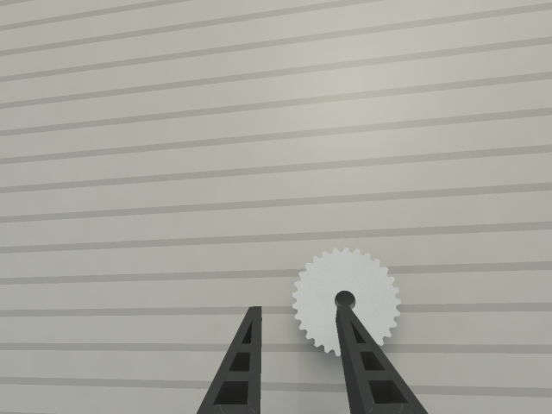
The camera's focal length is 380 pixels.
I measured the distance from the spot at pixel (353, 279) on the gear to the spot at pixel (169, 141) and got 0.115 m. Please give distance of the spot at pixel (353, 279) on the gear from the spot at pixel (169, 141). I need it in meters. 0.115 m
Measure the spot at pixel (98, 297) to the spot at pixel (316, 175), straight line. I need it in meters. 0.124 m
